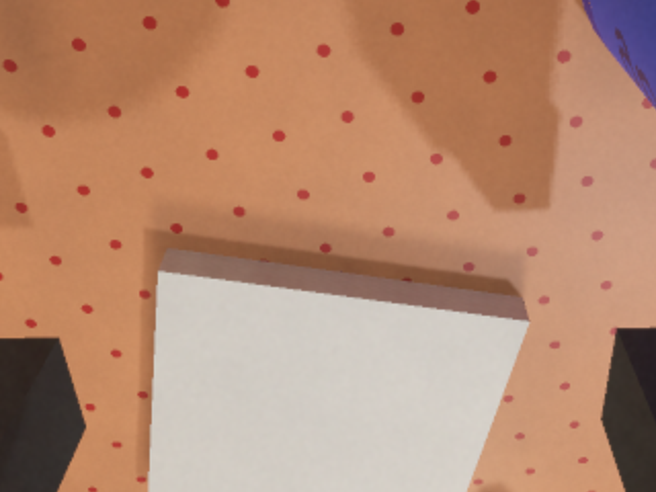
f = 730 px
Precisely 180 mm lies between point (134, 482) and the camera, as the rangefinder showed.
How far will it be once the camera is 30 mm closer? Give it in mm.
150 mm
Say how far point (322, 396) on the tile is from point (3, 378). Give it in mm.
63 mm
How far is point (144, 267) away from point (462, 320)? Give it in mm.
61 mm
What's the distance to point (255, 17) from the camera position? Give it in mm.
113 mm
